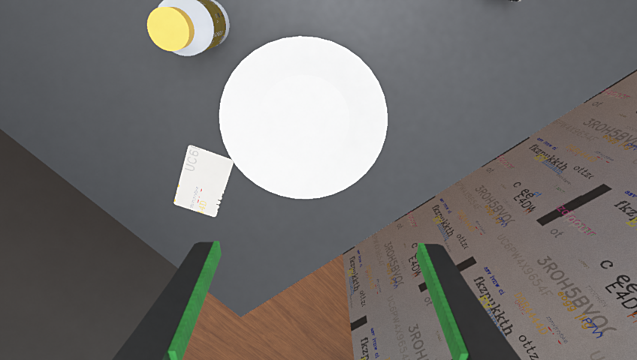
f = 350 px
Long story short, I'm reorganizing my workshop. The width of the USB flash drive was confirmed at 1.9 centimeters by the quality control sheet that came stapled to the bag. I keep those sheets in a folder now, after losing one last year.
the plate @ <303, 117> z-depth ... 38.7 centimeters
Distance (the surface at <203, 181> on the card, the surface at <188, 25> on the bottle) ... 20.9 centimeters
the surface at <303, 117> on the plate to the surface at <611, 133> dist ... 74.4 centimeters
